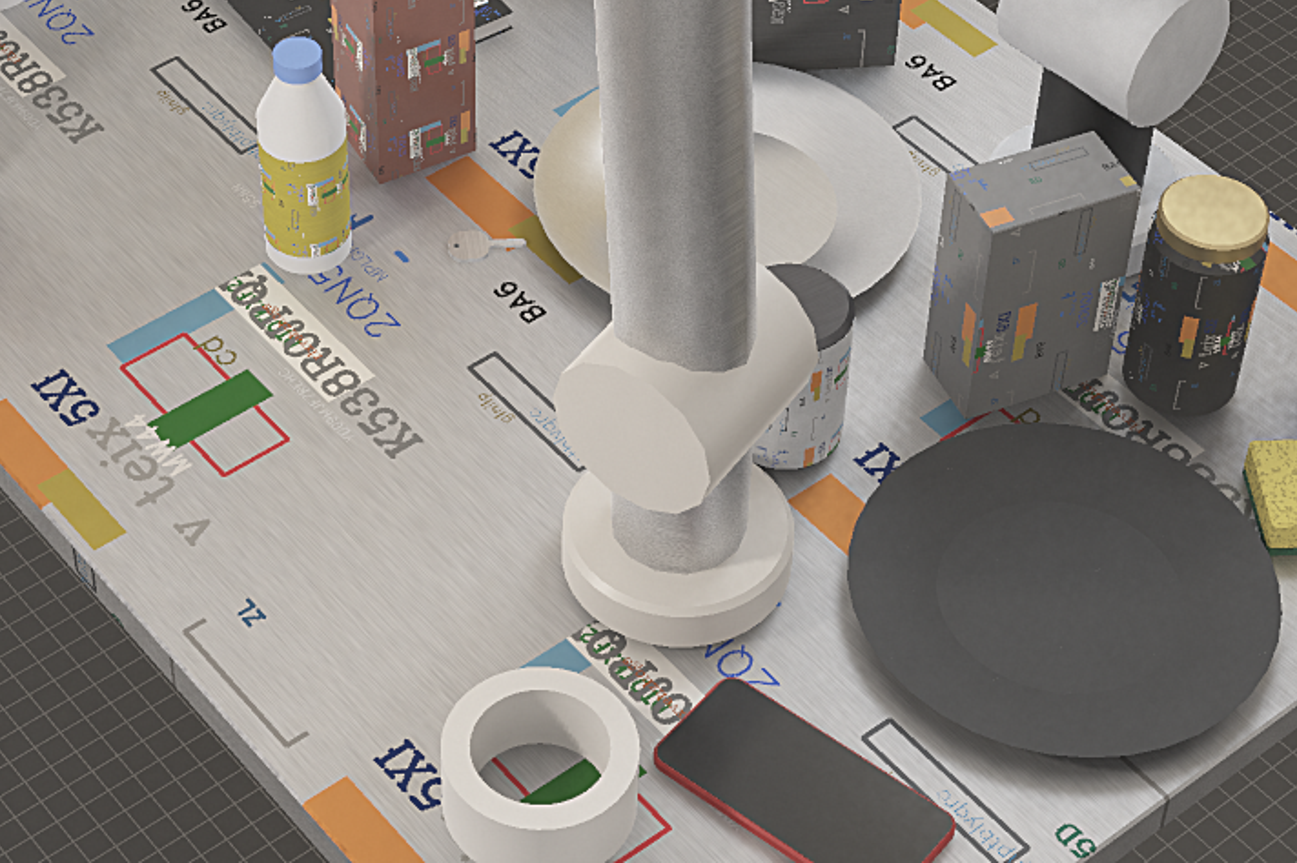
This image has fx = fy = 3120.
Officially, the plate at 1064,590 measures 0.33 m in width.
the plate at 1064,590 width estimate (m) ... 0.33
